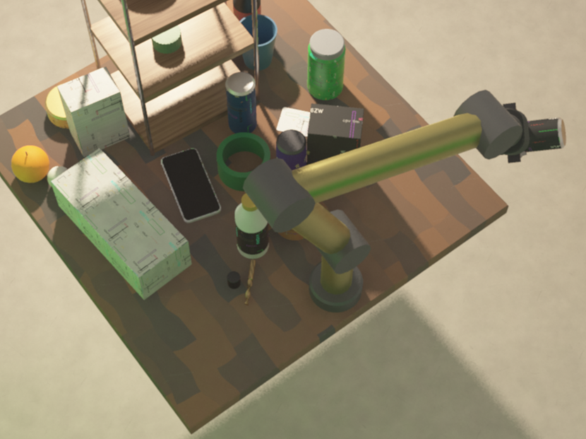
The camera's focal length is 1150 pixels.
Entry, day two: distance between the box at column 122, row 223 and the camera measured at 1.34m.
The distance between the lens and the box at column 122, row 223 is 1.34m.
